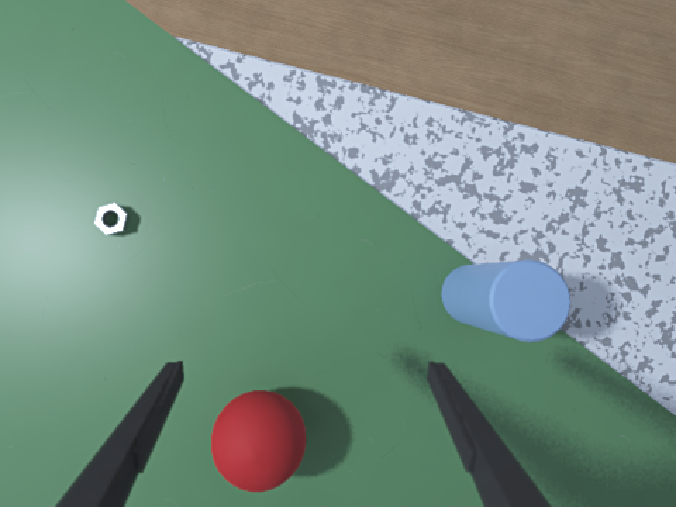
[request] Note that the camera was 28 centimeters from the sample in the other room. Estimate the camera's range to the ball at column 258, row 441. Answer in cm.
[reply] 17.1 cm.
